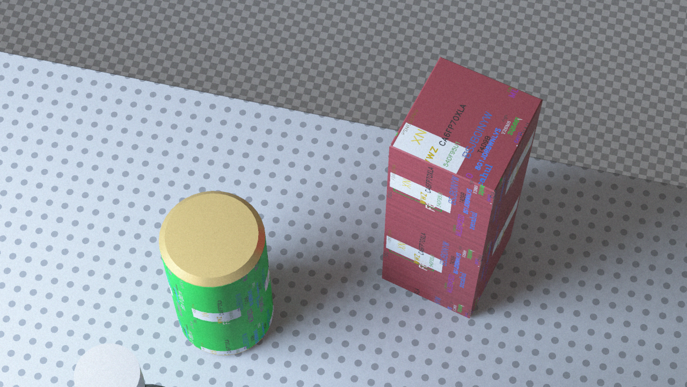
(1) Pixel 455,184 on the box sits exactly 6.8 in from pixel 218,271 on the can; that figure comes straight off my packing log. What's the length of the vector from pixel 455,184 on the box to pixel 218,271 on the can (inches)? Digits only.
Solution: 6.8
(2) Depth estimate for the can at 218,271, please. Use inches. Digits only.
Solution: 37.6
